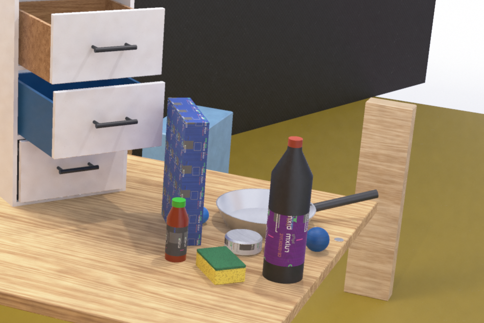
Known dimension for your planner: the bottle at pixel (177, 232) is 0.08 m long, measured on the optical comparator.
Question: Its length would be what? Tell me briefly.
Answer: 0.08 m end to end.

